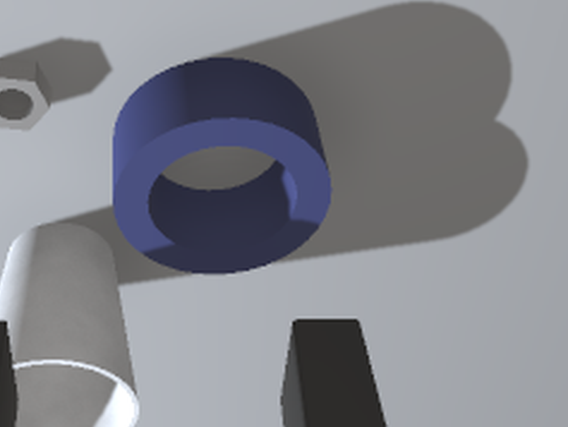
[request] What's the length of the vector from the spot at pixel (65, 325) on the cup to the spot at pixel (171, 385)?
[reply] I get 20.2 cm.
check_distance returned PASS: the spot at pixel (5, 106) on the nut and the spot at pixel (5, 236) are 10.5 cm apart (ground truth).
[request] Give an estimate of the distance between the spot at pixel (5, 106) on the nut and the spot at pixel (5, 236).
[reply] You said it's 10.5 cm.
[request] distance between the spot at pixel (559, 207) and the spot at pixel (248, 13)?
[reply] It comes to 24.1 cm.
